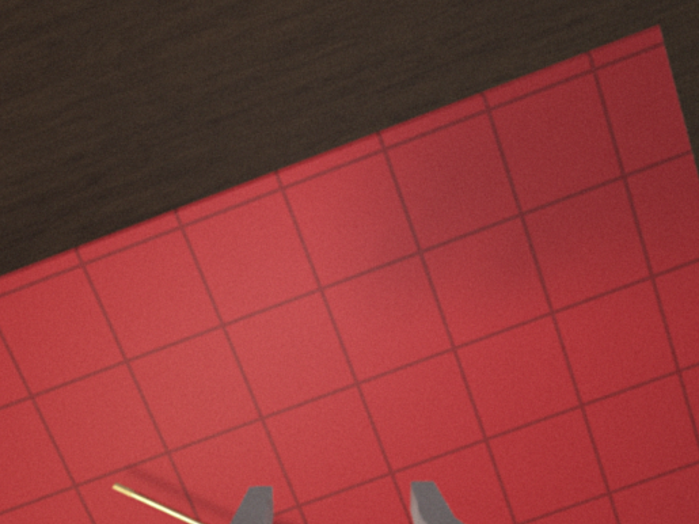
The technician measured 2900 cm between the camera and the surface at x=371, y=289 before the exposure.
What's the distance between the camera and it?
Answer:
I think there's been a mix-up: it looks like 22.5 cm, not 2900 cm.
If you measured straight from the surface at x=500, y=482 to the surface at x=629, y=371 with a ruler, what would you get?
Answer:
8.7 cm
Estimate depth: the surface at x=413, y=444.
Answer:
23.4 cm
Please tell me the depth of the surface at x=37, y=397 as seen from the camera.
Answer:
22.5 cm
